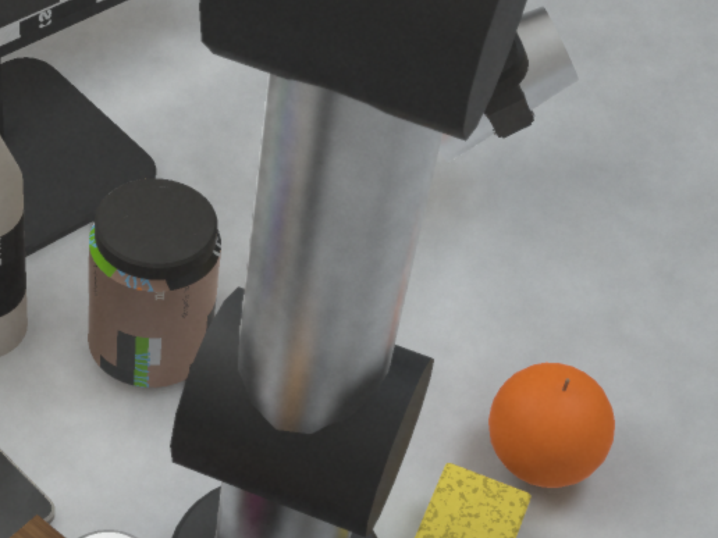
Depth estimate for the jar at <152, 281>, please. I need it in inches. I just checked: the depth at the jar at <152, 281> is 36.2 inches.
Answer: 36.2 inches
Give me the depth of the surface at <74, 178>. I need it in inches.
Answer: approximately 42.9 inches
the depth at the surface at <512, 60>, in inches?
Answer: approximately 35.2 inches
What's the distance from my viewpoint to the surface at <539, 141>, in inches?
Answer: approximately 46.8 inches
